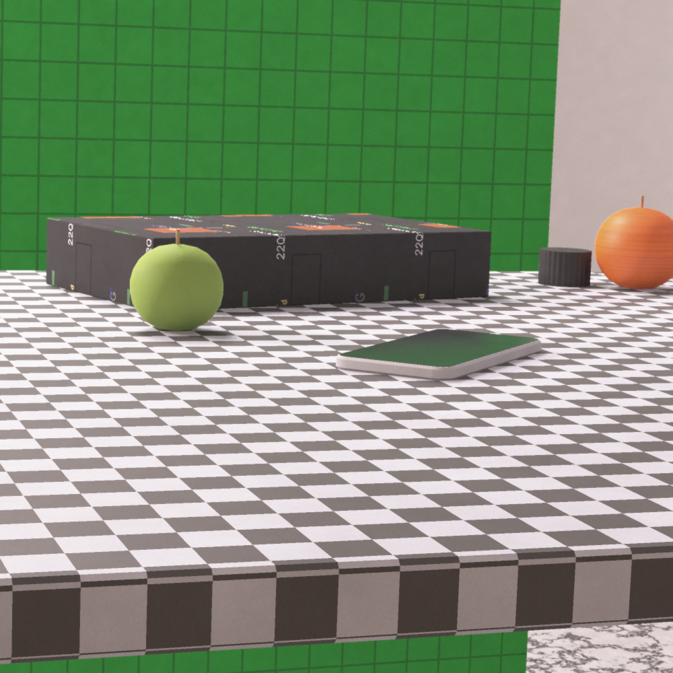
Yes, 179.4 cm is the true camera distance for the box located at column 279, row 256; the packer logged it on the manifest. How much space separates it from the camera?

179.4 cm

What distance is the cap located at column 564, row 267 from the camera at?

~205.7 cm

